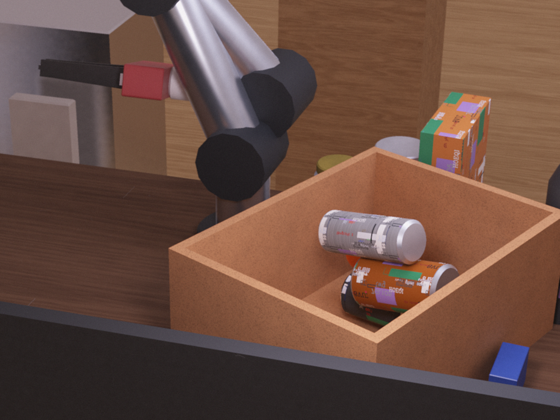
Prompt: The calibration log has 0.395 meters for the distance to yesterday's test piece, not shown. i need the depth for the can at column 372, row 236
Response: 1.414 meters

